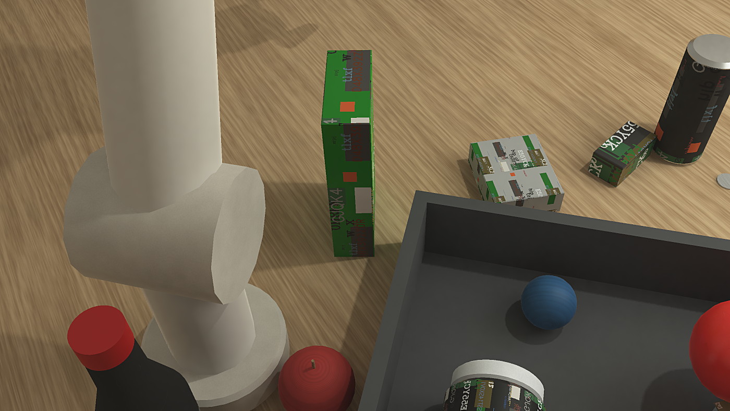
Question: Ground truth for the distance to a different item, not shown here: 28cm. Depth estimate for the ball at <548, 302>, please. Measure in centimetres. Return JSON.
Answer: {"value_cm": 59.2}

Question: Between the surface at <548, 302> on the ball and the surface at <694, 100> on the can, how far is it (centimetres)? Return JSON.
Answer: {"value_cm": 26.6}

